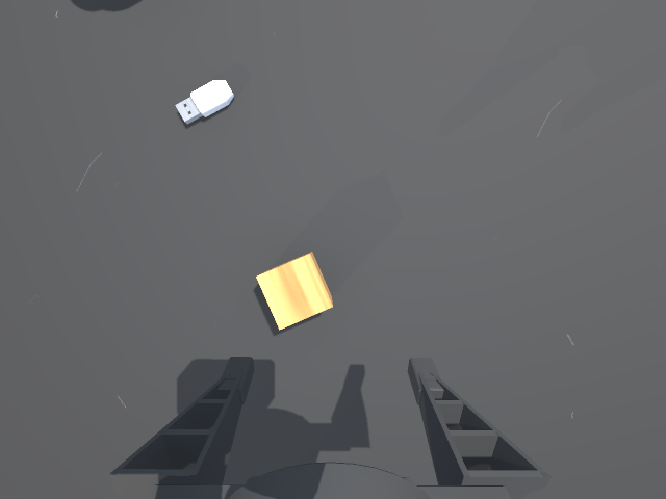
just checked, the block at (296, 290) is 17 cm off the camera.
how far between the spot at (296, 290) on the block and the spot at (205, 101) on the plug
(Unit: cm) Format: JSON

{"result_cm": 13}

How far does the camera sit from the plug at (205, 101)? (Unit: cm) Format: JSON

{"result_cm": 18.8}

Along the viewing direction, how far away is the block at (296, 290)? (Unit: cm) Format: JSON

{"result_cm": 17}

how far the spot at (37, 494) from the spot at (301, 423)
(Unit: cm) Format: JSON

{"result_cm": 17.9}

